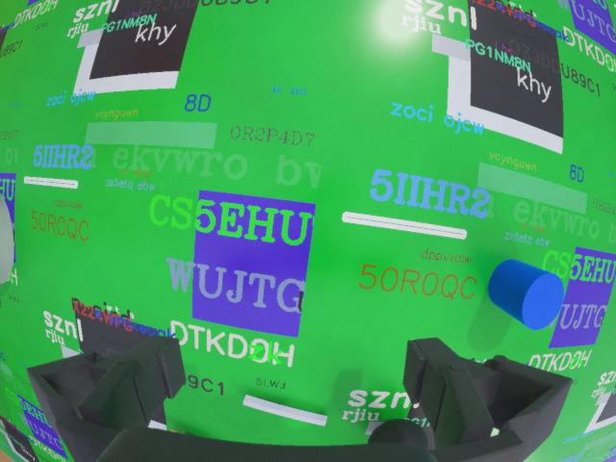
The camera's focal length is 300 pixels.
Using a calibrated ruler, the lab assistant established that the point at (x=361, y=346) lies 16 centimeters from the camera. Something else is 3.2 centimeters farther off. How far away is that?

19.2 centimeters.

